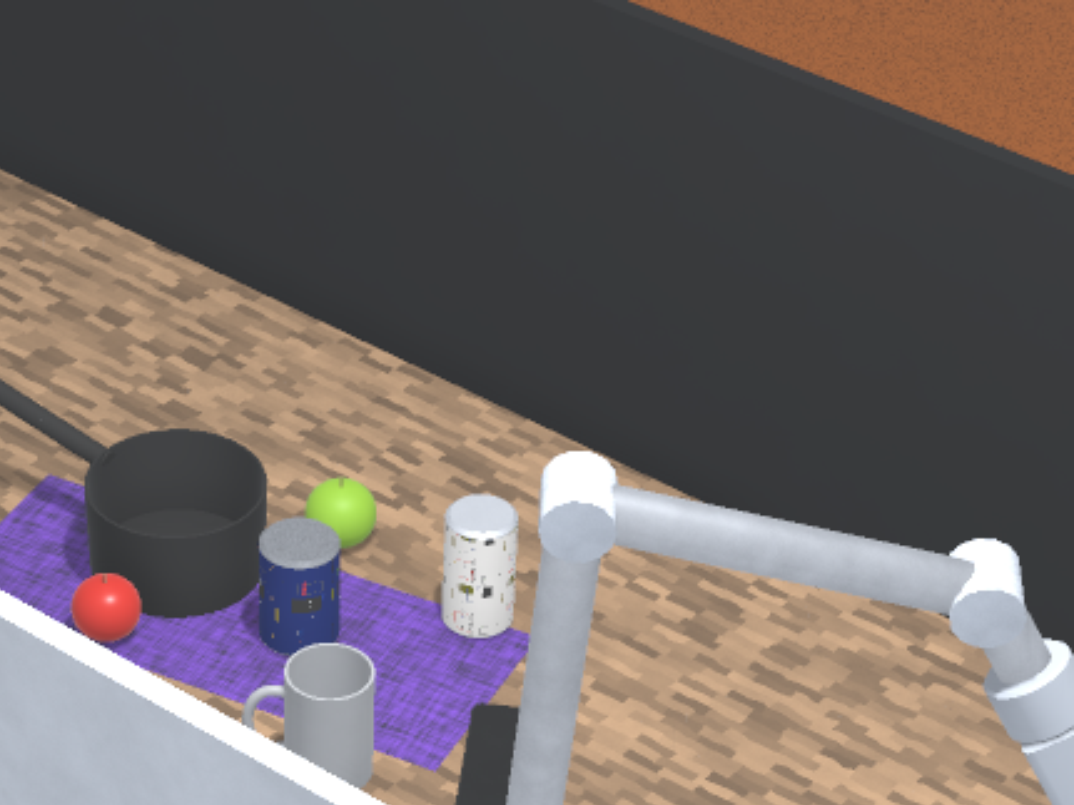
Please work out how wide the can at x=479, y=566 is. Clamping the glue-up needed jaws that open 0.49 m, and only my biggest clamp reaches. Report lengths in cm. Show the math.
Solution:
Distance ≈ 321.1 cm
Edge pixels: (445, 564), (515, 567)
Span in pixels = √((515 - 445)² + (567 - 564)²) = 70 px
Focal length ≈ 3550 px
Real span = distance · span in pixels / focal length = 321.1 · 70 / 3550 = 6.3 cm
